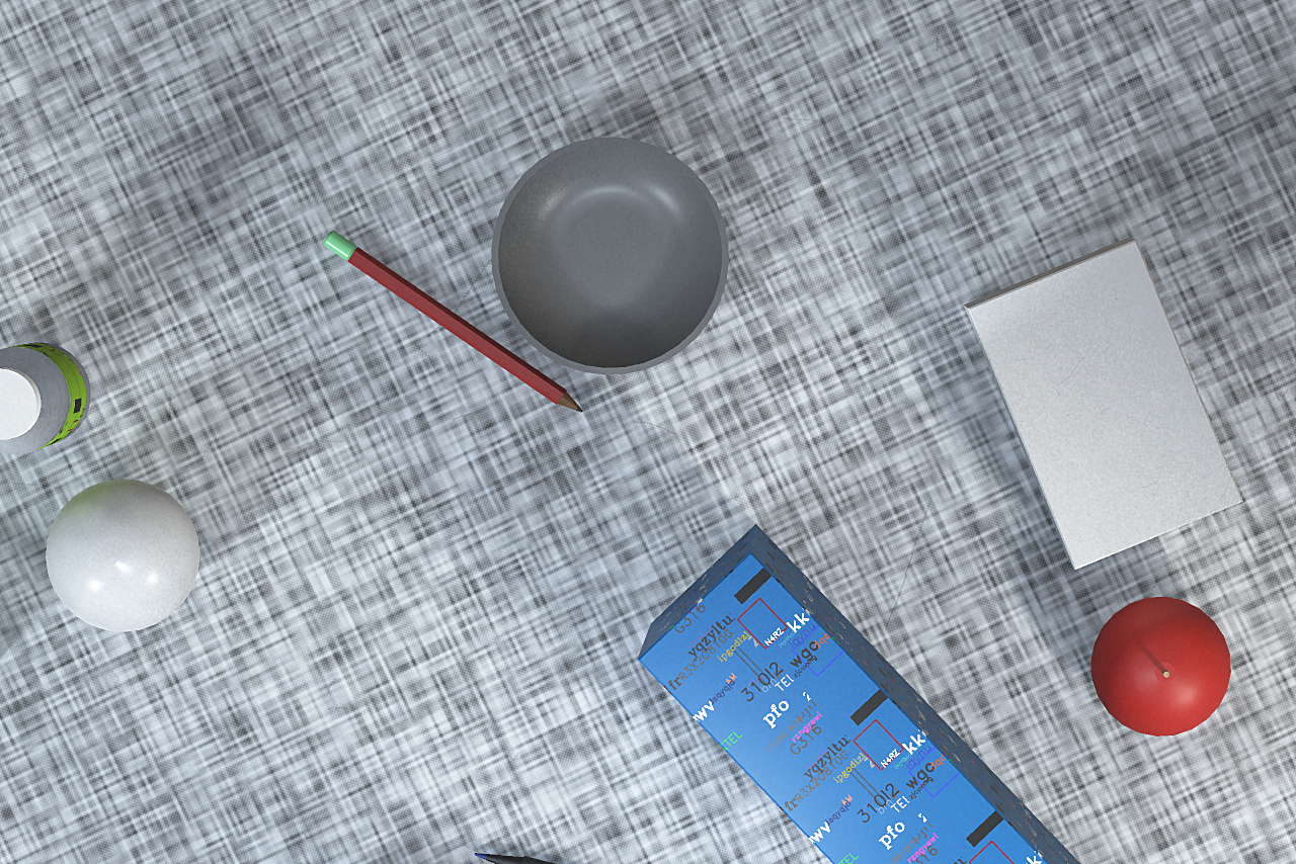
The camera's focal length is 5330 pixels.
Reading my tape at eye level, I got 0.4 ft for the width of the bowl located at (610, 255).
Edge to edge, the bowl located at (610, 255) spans 0.4 ft.
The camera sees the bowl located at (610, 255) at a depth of 9.1 ft.
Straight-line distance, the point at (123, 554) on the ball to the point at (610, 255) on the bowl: 1 ft.
